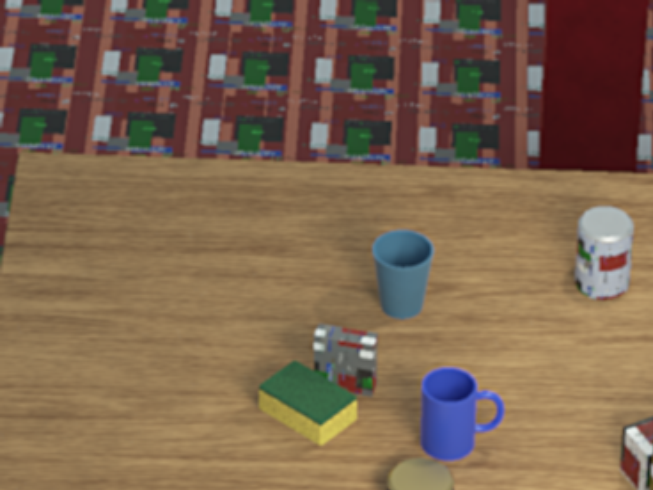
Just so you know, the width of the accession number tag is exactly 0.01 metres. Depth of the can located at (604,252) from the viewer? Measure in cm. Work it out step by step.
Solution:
Physical size ≈ 7.1 cm
Endpoints: (578, 251), (631, 254)
Apparent size = √((631 - 578)² + (254 - 251)²) = 53 px
Focal length ≈ 3850 px
Distance = focal length · physical size / apparent size = 3850 · 7.1 / 53 = 515.8 cm
